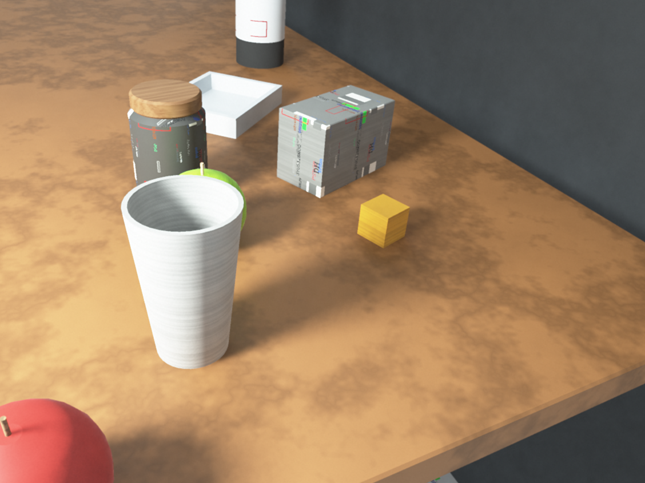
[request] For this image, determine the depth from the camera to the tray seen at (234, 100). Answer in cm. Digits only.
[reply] 76.6
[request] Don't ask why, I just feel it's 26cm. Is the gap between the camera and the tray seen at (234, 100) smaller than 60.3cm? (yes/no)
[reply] no
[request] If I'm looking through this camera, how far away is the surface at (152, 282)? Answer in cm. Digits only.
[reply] 32.5
